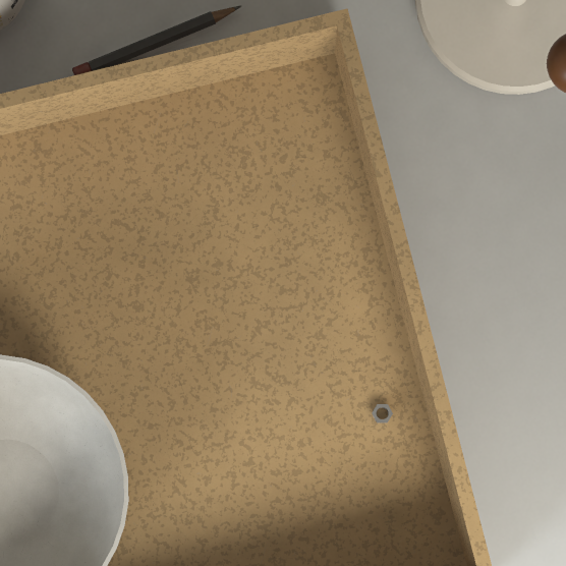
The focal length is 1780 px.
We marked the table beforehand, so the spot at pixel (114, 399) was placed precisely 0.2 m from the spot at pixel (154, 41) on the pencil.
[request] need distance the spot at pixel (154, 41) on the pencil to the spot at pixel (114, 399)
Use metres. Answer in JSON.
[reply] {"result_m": 0.2}
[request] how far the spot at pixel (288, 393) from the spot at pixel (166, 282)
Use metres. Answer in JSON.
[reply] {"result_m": 0.09}
